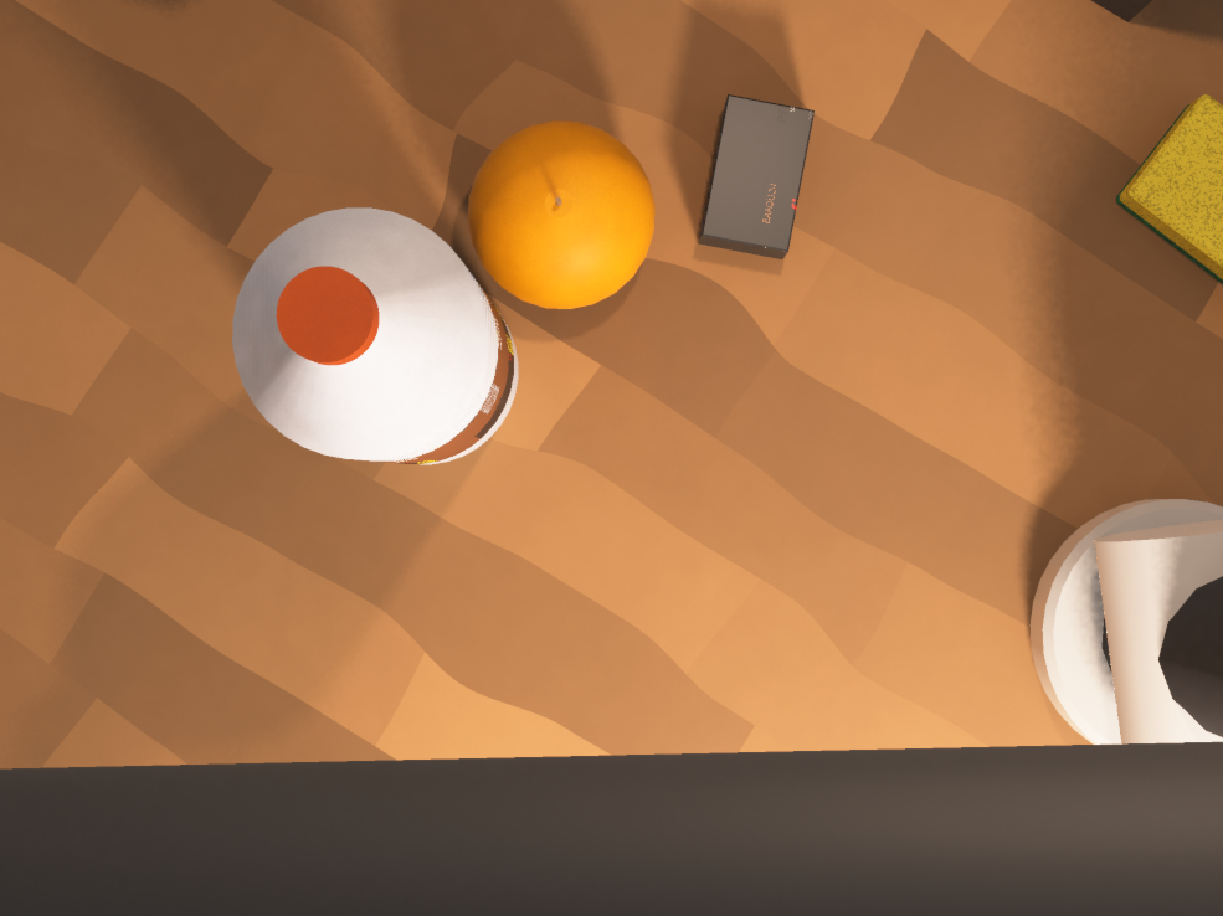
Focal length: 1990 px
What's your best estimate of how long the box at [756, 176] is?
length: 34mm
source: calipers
34mm.
